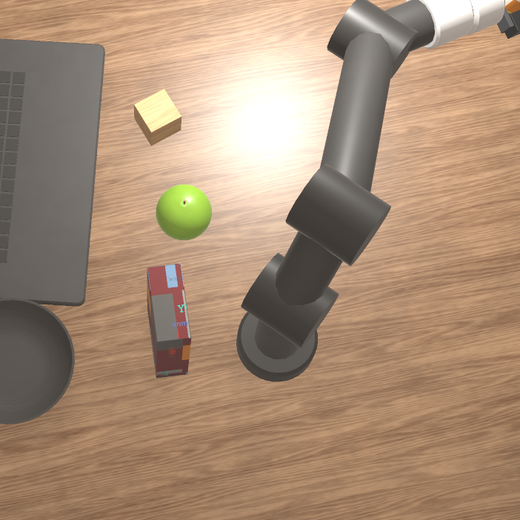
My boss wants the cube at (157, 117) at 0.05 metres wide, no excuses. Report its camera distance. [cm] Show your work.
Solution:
True span ~ 5.2 cm
Endpoints: (139, 126), (175, 107)
Span in the image = sqrt((175 - 139)**2 + (126 - 107)**2) = 41 px
Focal length ~ 1420 px
Depth = focal length * true span / span in the image = 1420 * 5.2 / 41 = 180.1 cm
